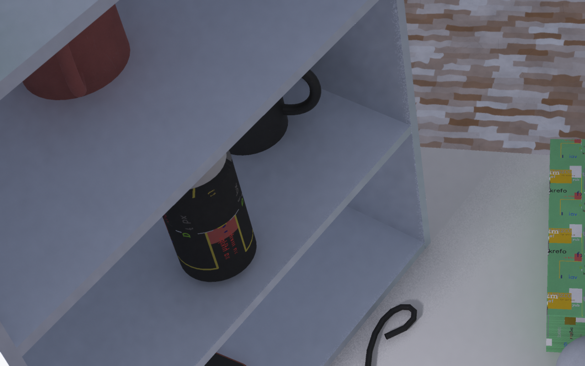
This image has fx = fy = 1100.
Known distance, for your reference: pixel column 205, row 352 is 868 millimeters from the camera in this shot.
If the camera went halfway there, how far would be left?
434 millimeters
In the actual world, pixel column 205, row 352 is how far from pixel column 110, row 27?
263 millimeters
